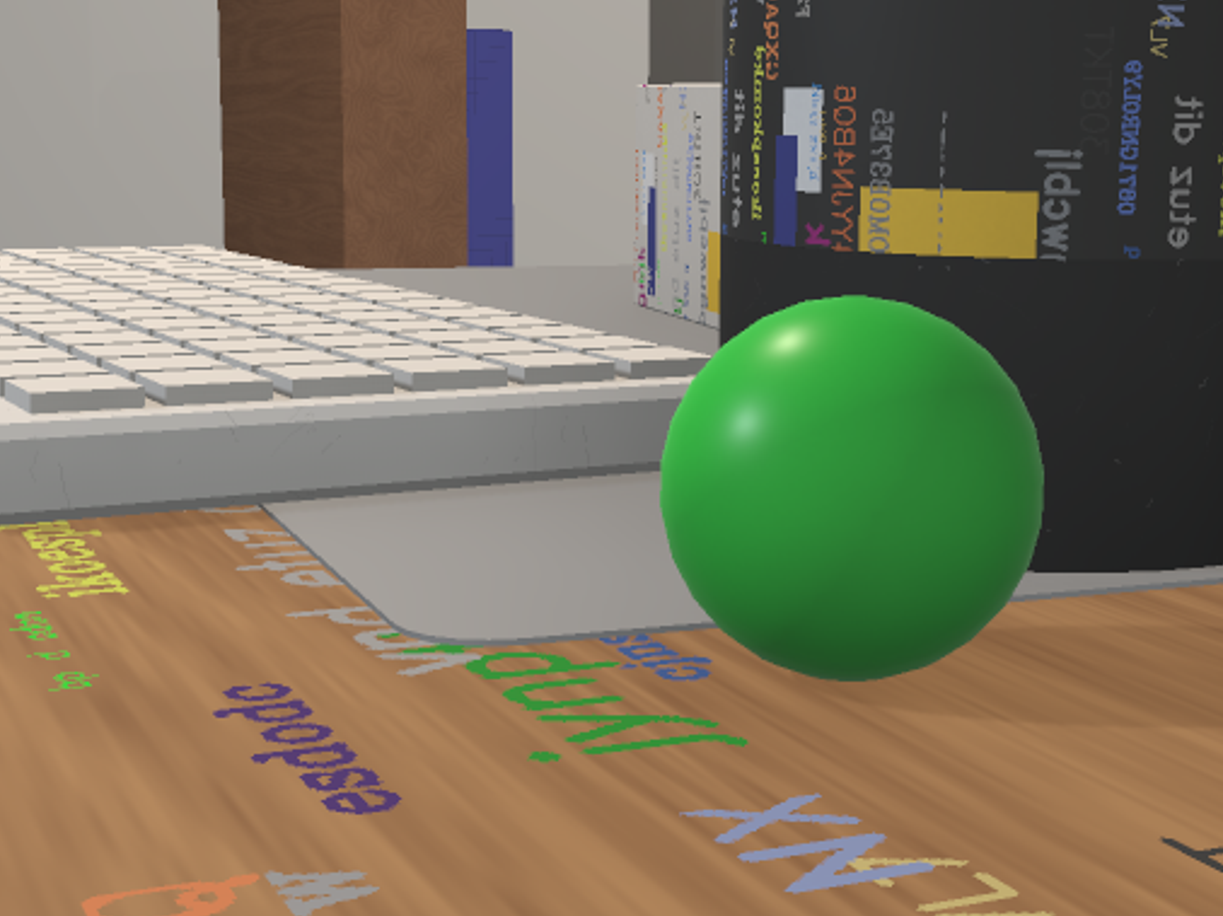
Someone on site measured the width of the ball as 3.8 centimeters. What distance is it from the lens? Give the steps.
Physical size = 3.8 cm, as given
Edges: (716, 624), (987, 352)
Size in pixels = √((987 − 716)² + (624 − 352)²) = 384 px
Focal length ≈ 2130 px
Distance from the camera = focal length × physical size ÷ size in pixels = 2130 × 3.8 ÷ 384 = 21.1 cm
